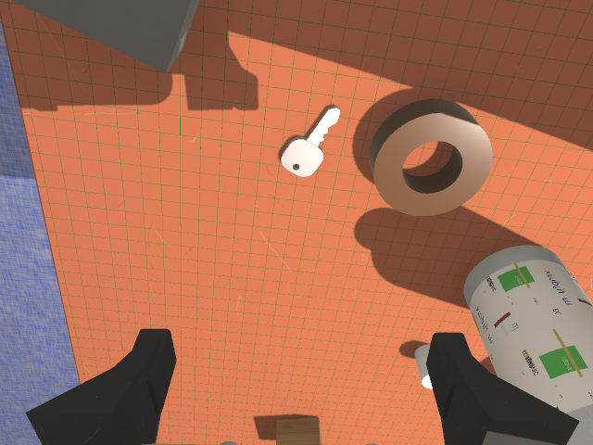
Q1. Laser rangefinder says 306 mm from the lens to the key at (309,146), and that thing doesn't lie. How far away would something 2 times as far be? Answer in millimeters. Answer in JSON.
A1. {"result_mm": 612}

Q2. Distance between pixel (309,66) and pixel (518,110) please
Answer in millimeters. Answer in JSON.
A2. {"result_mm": 138}

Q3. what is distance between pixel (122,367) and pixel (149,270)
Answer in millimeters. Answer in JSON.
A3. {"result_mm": 223}

